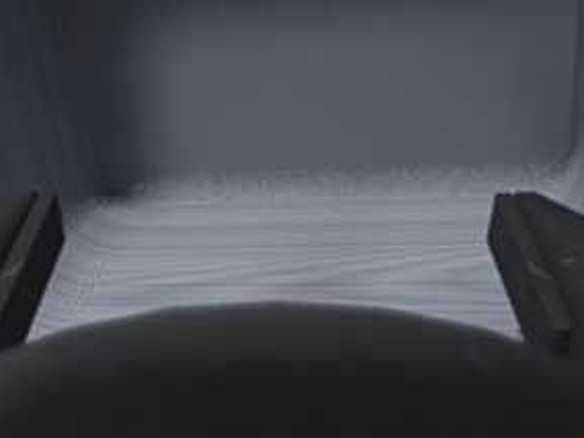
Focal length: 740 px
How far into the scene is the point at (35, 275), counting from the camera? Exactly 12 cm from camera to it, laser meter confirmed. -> 12 cm
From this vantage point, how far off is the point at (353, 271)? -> 22.3 cm
